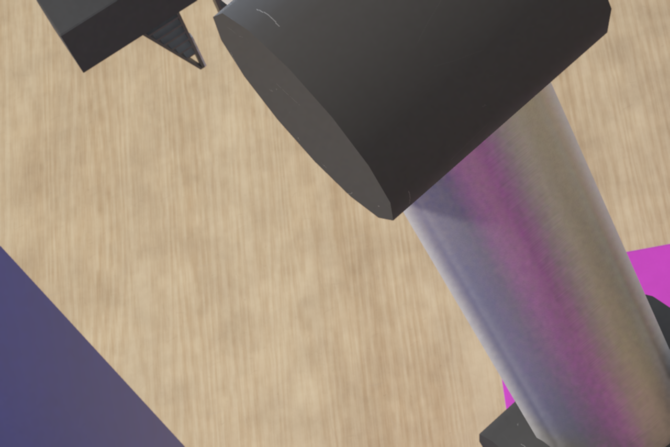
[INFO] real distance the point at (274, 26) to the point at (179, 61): 165 centimetres
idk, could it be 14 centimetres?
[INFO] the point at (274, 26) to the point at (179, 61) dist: 165 centimetres
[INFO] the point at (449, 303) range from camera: 202 centimetres
